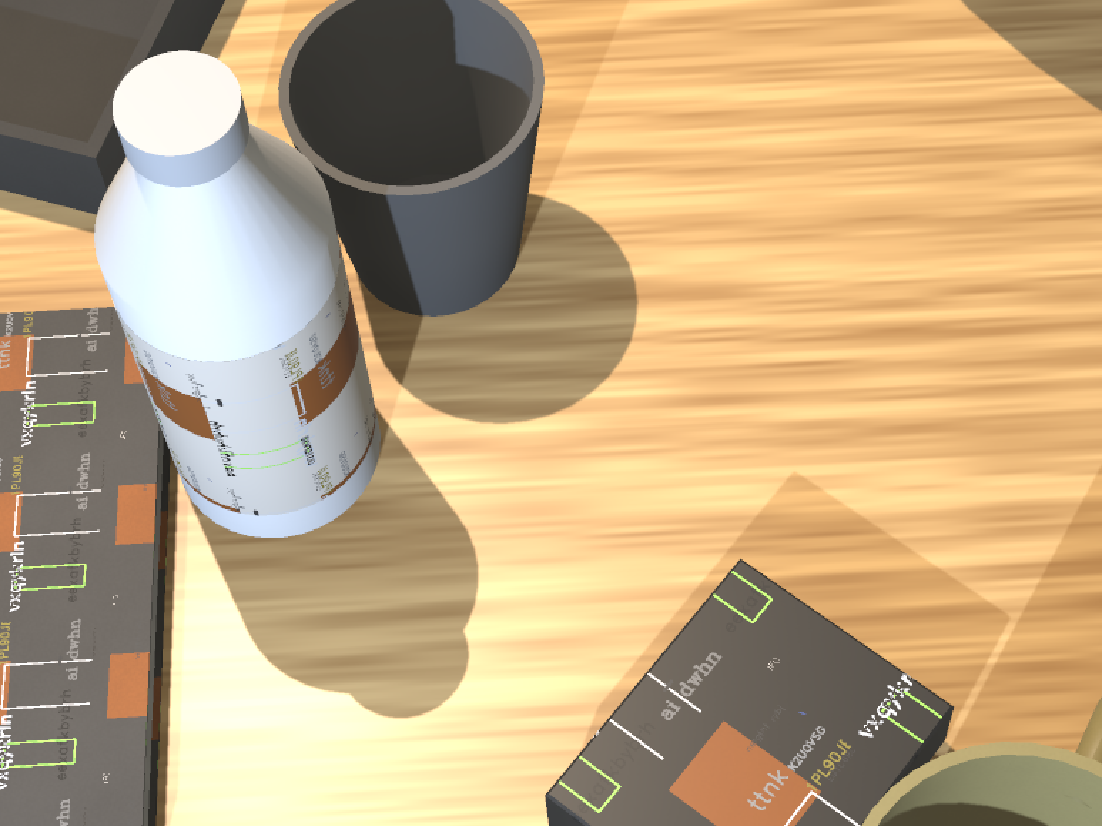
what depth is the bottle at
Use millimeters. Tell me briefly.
Close to 597 millimetres.
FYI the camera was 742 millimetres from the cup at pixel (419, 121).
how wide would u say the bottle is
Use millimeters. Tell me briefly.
58 millimetres wide.
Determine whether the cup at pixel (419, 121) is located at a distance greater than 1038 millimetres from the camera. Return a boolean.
False
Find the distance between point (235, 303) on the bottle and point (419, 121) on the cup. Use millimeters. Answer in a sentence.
I get 159 millimetres.
